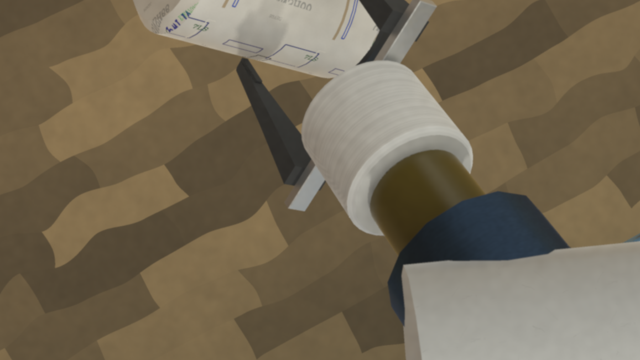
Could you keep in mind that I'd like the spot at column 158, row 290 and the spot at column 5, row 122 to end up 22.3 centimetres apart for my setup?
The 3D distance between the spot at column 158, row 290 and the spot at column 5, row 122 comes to 29.3 centimetres.
